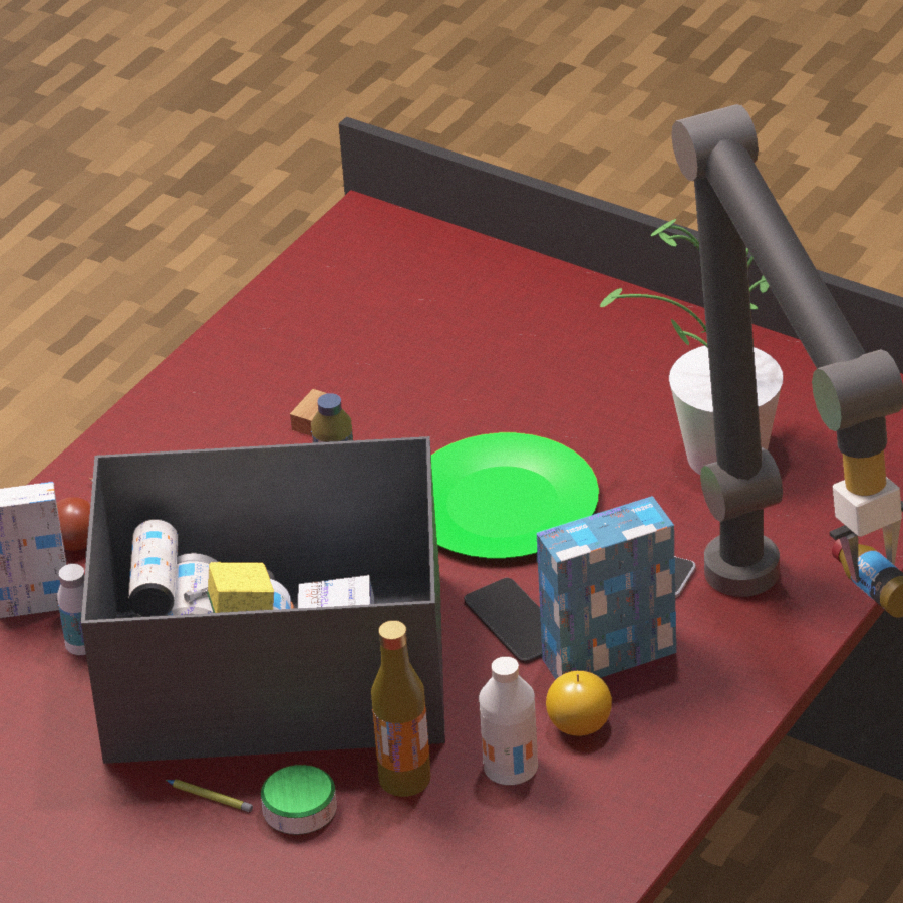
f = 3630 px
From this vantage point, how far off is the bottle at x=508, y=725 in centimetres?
About 413 cm.

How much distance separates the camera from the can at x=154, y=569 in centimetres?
Looks like 428 cm.

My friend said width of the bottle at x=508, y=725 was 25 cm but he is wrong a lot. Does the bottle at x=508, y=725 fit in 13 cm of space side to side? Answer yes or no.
Yes.

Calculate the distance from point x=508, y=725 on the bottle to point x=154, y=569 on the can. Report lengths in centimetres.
My estimate is 48 cm.

